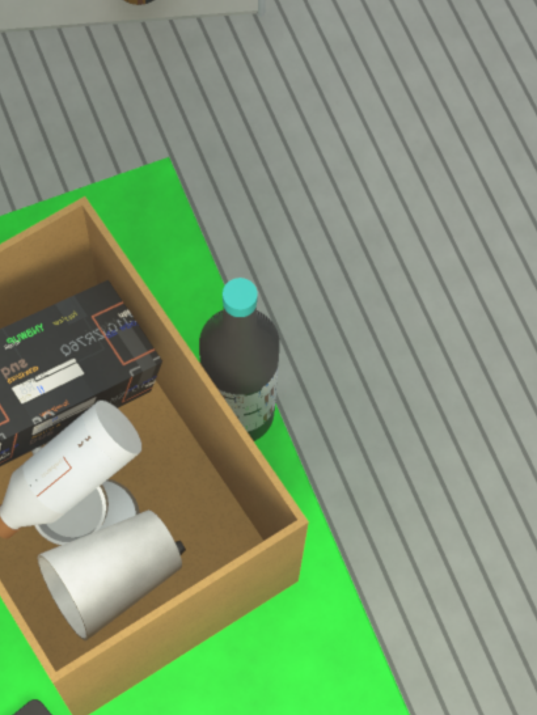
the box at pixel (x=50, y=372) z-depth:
1.45 meters.
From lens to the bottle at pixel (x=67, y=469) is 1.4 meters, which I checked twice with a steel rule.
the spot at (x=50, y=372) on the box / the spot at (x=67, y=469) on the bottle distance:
0.11 meters.
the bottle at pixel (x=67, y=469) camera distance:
1.4 meters.
